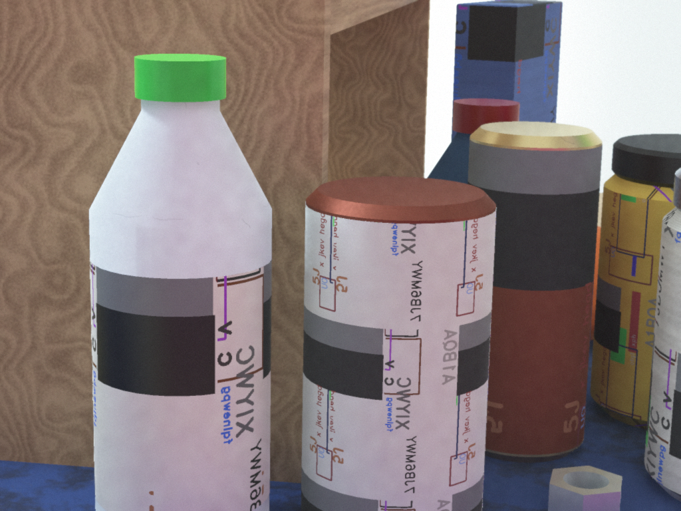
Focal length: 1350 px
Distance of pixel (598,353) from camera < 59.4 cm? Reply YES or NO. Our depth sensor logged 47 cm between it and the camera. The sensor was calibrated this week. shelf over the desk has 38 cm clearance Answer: YES
